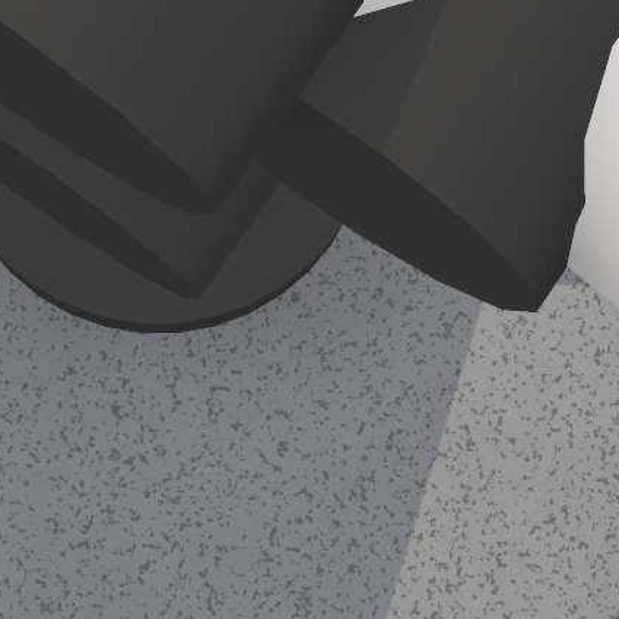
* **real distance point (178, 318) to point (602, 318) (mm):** 114
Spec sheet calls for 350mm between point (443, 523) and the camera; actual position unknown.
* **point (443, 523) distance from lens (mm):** 641
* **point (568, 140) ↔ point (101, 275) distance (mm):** 243
